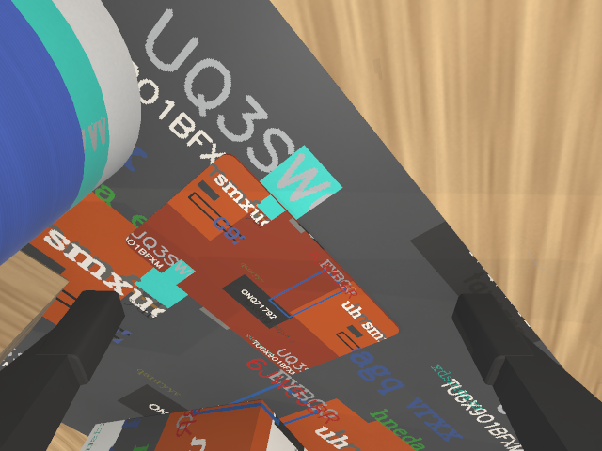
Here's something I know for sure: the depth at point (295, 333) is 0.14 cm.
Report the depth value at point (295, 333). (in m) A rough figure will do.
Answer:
0.14 cm can't be right. It looks like about 0.14 metres.
